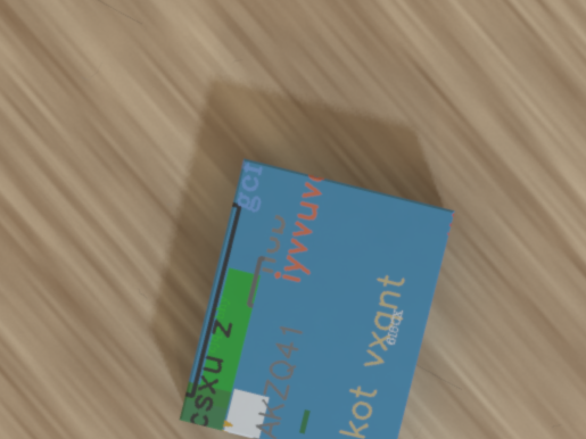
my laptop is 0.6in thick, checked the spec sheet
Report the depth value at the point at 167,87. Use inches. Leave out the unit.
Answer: 17.1
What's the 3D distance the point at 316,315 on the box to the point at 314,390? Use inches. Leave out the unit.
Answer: 0.9
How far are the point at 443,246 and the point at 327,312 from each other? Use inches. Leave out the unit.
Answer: 1.7
